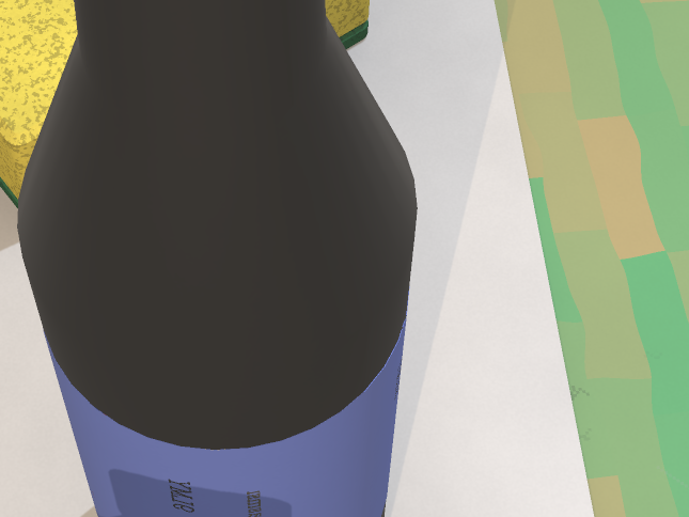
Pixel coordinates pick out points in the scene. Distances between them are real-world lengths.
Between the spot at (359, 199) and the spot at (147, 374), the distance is 3.9 centimetres.
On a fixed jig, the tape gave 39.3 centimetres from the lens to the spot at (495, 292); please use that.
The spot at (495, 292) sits 39.3 centimetres from the camera.
